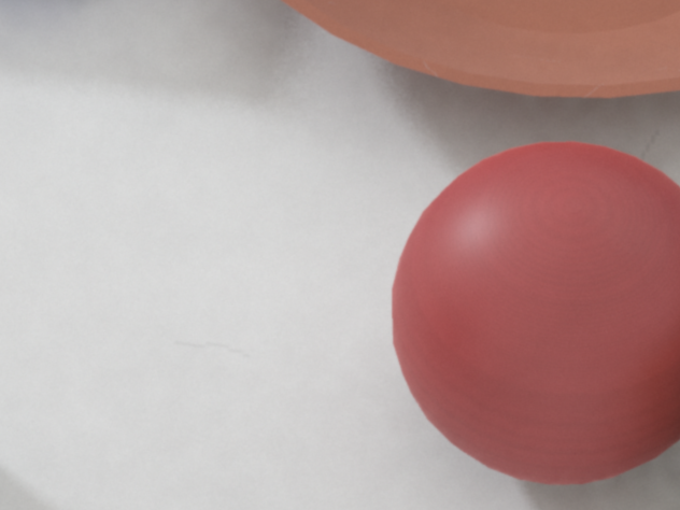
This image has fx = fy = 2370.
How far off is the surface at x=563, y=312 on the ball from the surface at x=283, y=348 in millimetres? 75 mm
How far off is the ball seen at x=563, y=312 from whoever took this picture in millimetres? 364 mm
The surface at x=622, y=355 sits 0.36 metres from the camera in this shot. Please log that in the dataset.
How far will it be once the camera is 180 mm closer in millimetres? 180 mm
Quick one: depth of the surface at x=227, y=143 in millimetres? 446 mm
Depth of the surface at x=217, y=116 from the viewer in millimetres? 450 mm
